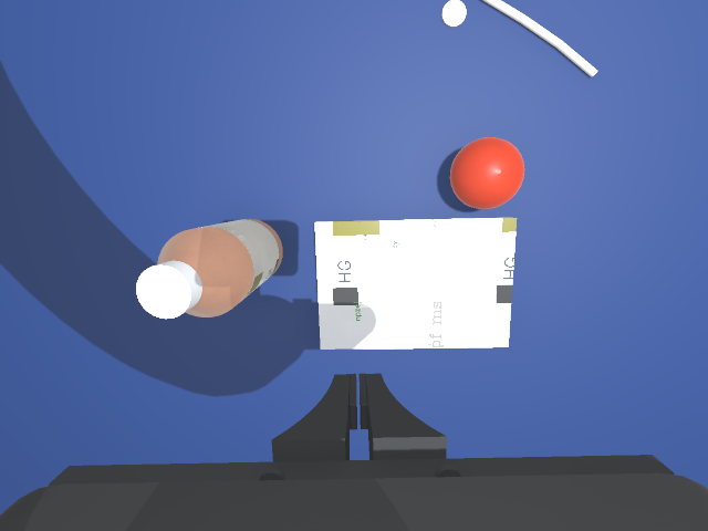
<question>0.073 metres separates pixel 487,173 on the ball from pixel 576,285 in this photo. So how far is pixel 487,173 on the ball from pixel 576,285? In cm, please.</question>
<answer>7.3 cm</answer>
